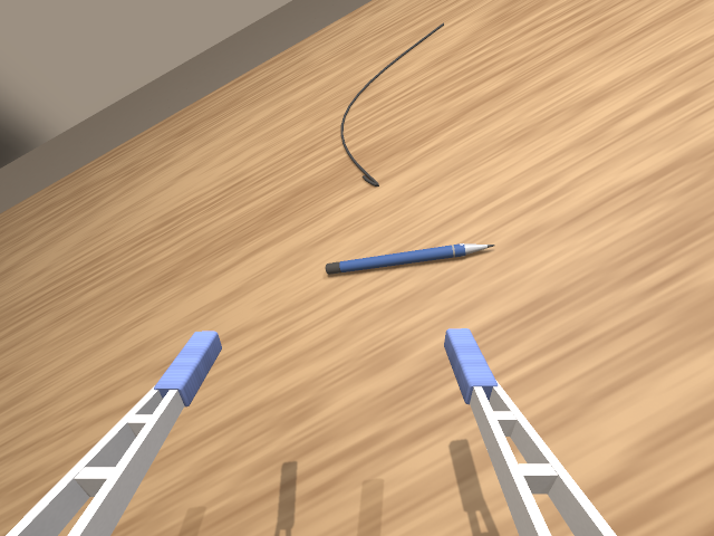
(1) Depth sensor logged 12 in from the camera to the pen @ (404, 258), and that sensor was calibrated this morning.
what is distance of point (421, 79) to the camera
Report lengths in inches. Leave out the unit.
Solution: 19.3
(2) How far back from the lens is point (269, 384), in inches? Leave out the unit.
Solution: 11.4
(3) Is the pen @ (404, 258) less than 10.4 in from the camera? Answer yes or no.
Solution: no
